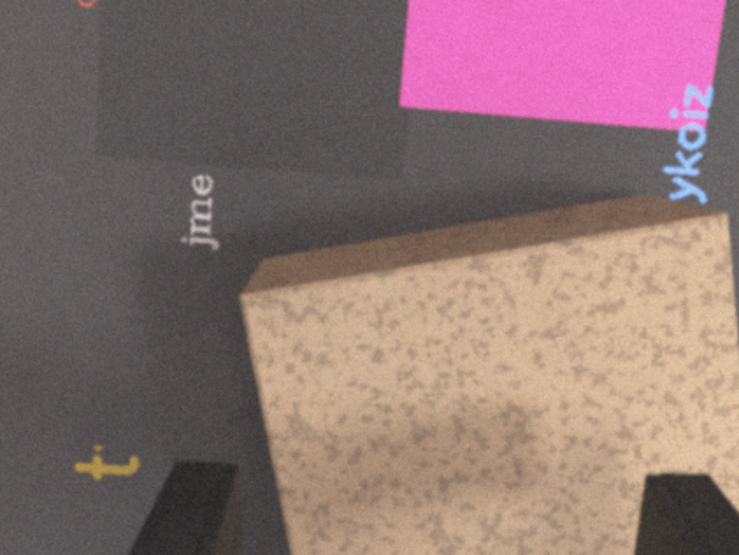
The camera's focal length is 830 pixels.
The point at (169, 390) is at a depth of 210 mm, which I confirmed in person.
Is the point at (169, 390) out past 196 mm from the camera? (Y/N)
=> Y.
